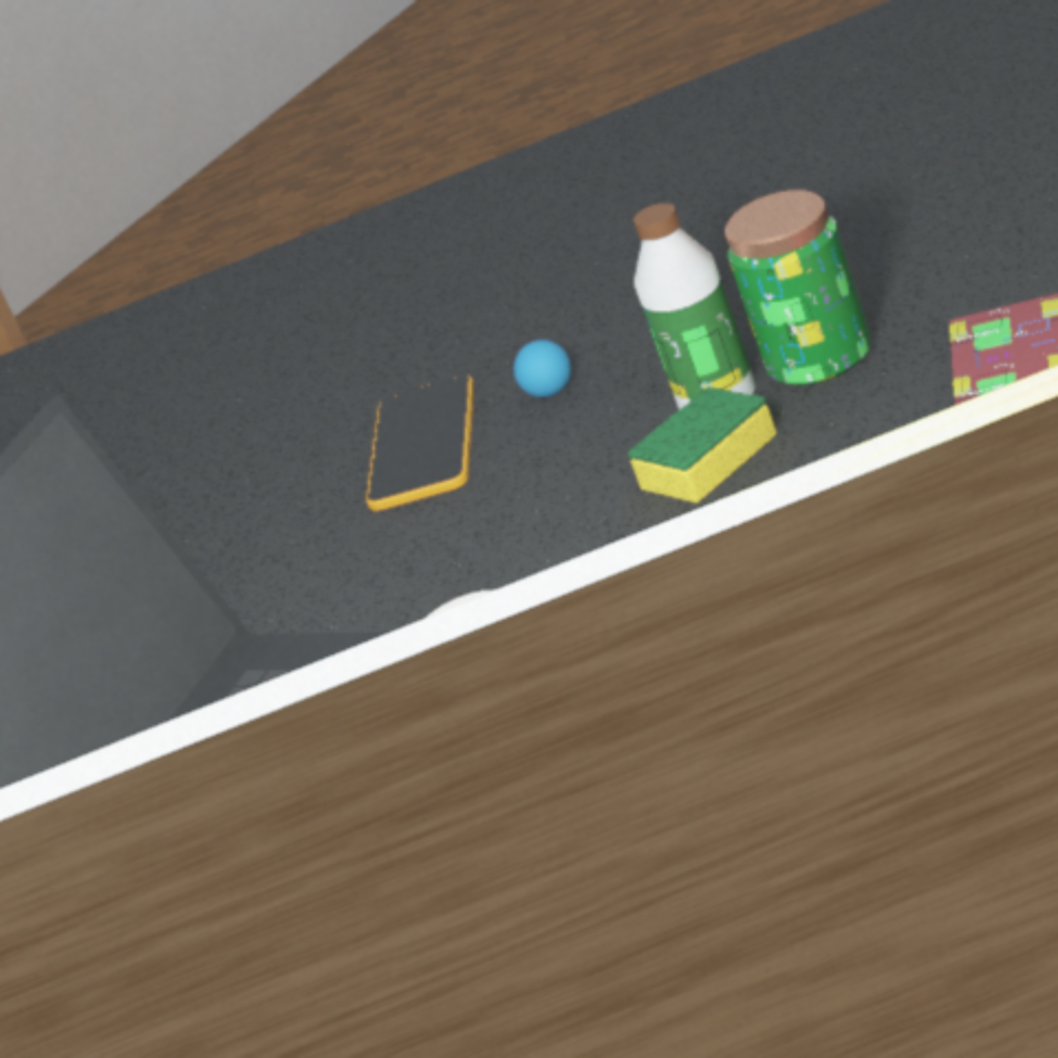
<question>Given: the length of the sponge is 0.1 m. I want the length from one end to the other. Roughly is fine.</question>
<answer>0.1 m</answer>
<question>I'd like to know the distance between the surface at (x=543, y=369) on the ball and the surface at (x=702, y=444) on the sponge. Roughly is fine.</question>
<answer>0.2 m</answer>
